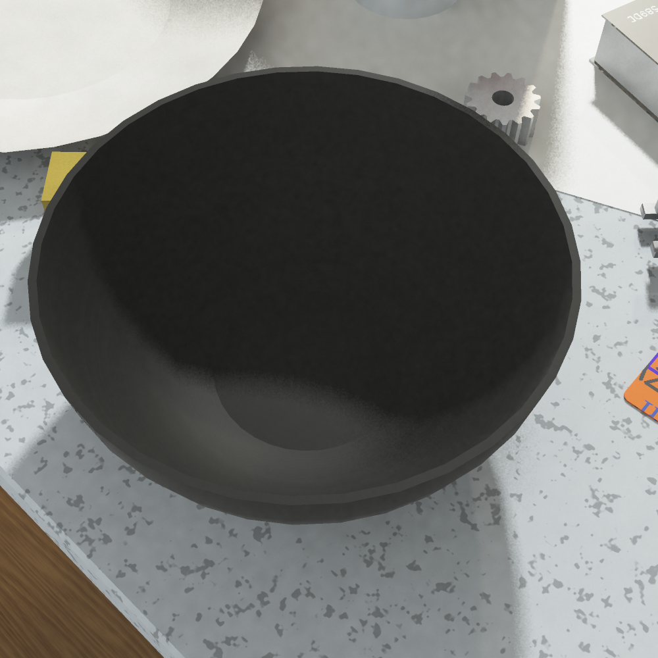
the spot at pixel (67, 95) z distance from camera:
50.1 centimetres
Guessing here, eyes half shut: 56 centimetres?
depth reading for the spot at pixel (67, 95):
50.1 centimetres
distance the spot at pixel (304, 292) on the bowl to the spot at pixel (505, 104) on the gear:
14.5 centimetres
